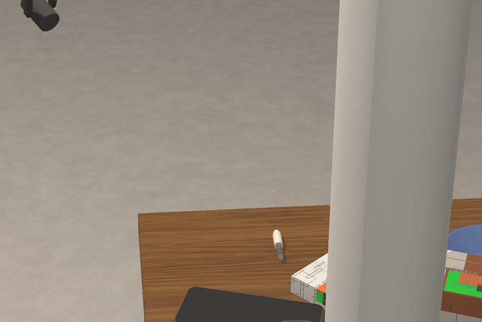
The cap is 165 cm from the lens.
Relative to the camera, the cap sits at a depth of 165 cm.
